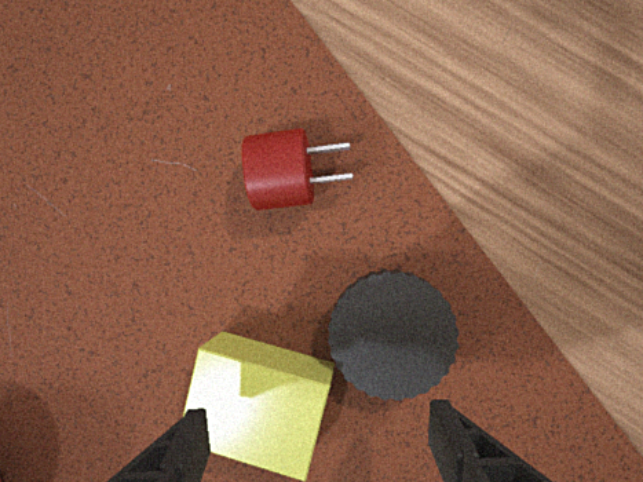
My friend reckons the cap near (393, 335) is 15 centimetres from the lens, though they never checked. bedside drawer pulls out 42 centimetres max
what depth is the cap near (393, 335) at 16.2 centimetres
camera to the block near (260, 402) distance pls 15.6 centimetres
